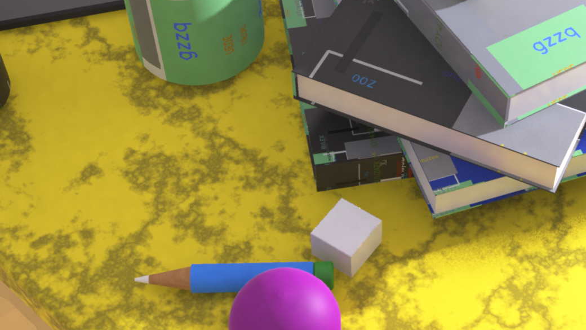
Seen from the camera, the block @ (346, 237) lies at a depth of 626 mm.
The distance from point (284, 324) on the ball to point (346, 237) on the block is 84 mm.
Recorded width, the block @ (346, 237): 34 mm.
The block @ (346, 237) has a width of 34 mm.
